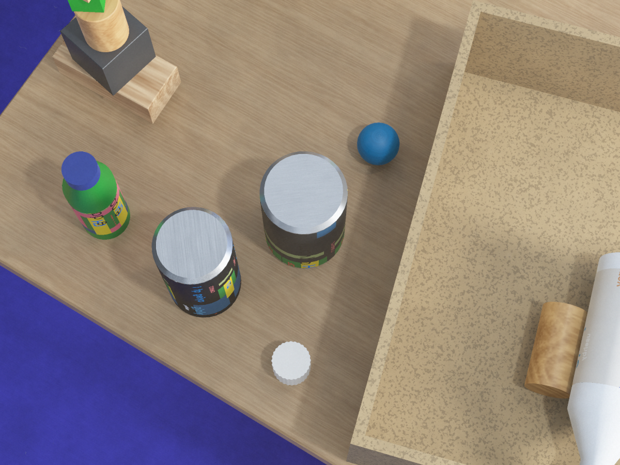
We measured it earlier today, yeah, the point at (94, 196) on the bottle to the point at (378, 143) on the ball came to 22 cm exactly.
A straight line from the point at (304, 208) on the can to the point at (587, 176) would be 24.8 cm long.
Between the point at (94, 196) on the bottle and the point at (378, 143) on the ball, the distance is 22 cm.
